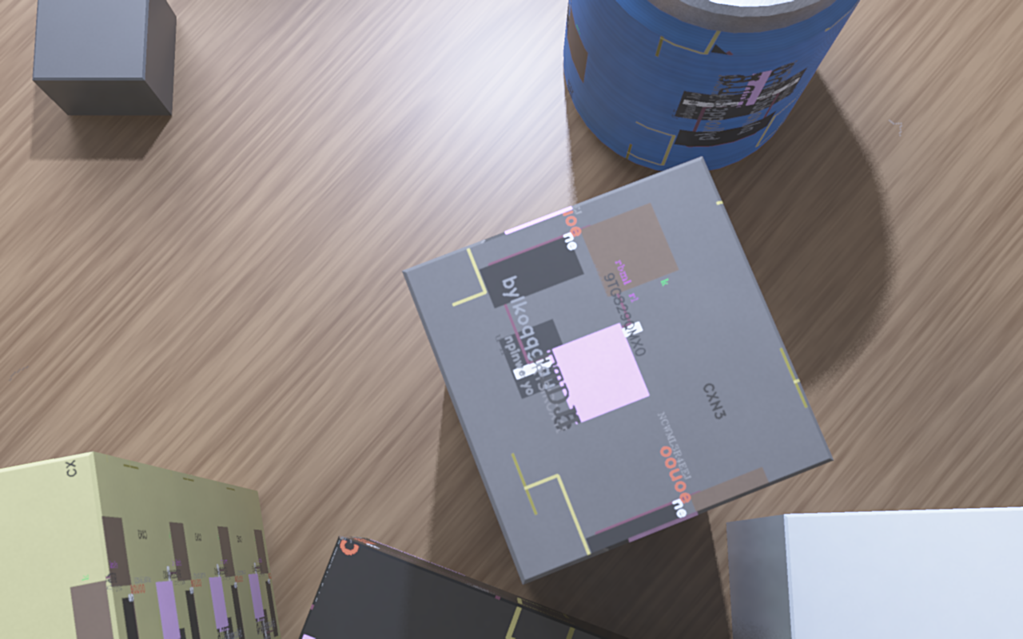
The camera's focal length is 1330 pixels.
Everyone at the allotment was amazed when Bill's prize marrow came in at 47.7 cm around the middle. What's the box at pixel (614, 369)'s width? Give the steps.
Depth ~ 27.7 cm
Edges: (462, 427), (767, 306)
Apparent size = sqrt((767 - 462)**2 + (427 - 306)**2) = 328 px
Physical size = depth * apparent size / focal length = 27.7 * 328 / 1330 = 6.8 cm
